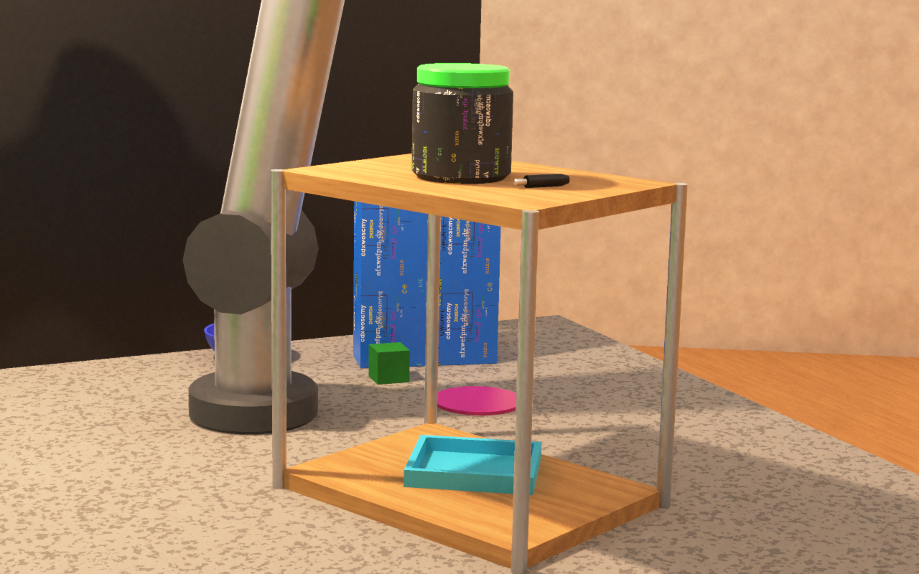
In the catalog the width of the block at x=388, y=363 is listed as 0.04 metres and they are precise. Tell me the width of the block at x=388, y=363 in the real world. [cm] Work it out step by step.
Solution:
True size ≈ 4.0 cm (your figure)
So the width is 4.0 cm.
